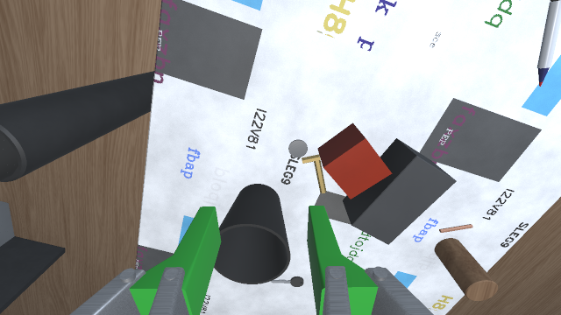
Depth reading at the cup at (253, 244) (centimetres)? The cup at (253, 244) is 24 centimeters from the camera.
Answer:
24 centimeters
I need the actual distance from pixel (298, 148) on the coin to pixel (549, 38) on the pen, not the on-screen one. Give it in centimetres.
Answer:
roughly 20.8 centimeters
